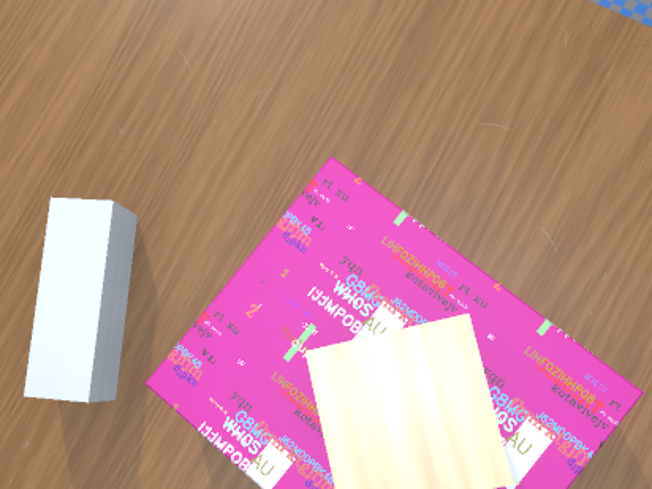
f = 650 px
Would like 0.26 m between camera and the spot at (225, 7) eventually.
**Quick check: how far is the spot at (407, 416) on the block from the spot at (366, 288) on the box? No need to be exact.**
Somewhere around 0.07 m.

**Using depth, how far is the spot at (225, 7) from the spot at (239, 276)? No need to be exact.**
About 0.15 m, straight-line.

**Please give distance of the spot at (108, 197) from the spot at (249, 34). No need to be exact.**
My estimate is 0.1 m.

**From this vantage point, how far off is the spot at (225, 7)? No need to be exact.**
Estimated at 0.33 m.

